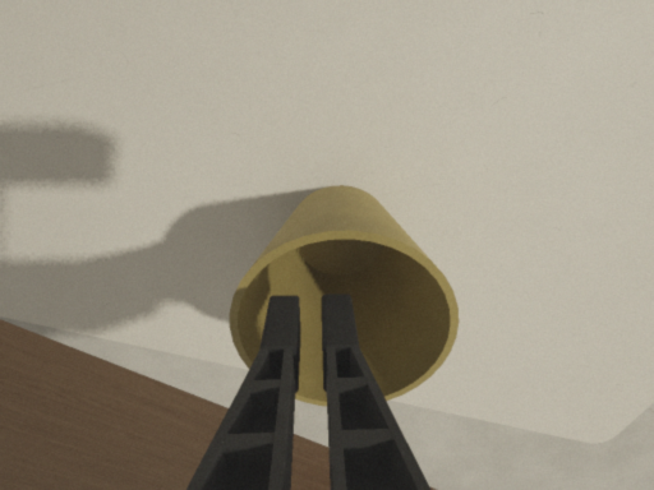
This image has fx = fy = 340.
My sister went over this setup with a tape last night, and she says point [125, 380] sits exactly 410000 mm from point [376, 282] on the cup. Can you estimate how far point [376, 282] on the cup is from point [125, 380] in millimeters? That 410000 mm doesn't fit this picture. I'd estimate 1802 mm.
